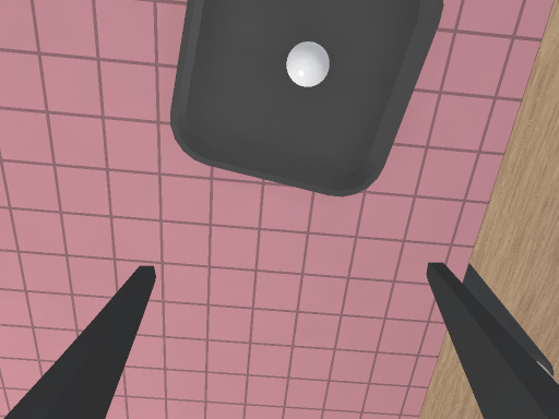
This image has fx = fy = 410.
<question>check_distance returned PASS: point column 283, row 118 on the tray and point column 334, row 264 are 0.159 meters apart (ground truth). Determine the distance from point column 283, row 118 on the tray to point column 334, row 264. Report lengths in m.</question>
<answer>0.159 meters</answer>
